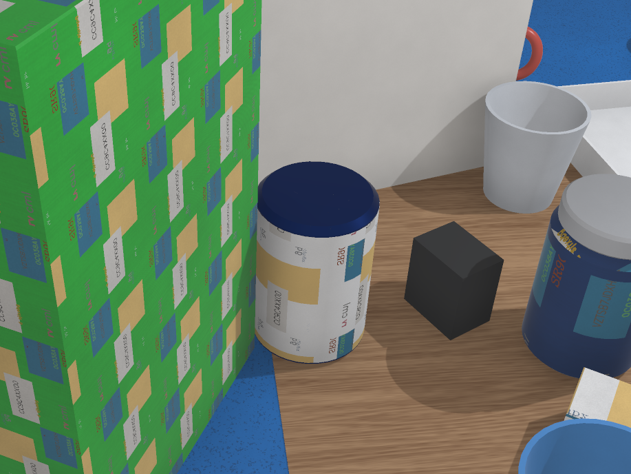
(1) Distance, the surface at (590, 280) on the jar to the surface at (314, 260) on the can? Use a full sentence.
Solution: A string stretched from the surface at (590, 280) on the jar to the surface at (314, 260) on the can would measure 16.1 centimeters.
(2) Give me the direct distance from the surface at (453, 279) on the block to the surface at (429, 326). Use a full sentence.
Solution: The segment joining the surface at (453, 279) on the block and the surface at (429, 326) has a length of 4.9 centimeters.
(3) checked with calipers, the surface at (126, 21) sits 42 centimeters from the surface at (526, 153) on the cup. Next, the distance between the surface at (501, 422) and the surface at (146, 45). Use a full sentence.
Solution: The direct distance between the surface at (501, 422) and the surface at (146, 45) works out to 32.9 centimeters.
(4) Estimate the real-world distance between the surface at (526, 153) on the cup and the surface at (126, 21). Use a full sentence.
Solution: The segment joining the surface at (526, 153) on the cup and the surface at (126, 21) has a length of 42 centimeters.
